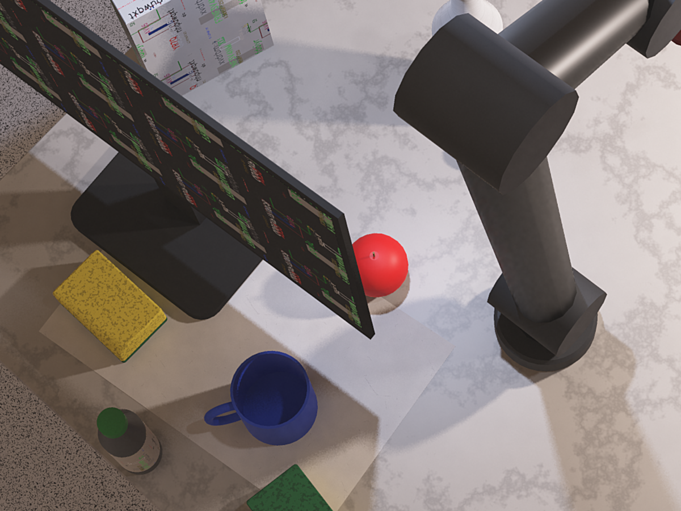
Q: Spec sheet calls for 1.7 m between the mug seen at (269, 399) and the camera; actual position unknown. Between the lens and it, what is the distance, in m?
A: 1.9 m, roughly.
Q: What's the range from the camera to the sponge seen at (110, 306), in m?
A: 1.9 m from the camera.
